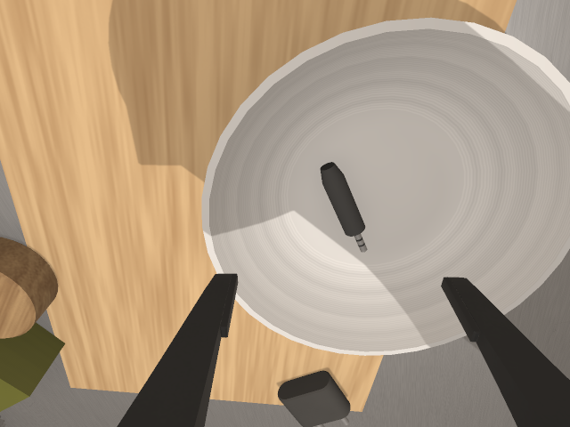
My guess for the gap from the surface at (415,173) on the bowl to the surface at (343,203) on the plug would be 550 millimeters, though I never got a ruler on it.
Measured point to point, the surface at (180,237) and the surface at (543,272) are 172 millimeters apart.
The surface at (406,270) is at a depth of 189 millimeters.
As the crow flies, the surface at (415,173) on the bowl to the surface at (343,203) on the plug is 37 millimeters.
